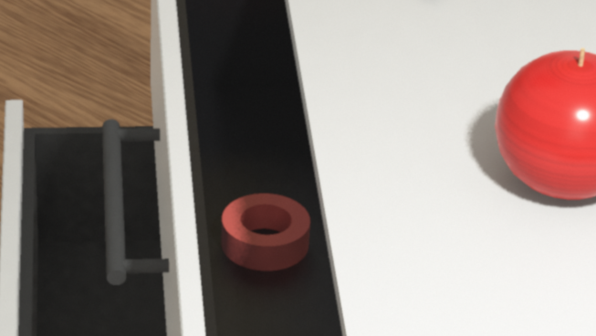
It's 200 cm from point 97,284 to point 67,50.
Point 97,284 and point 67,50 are 200 cm apart.
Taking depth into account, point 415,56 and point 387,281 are 22.3 cm apart.
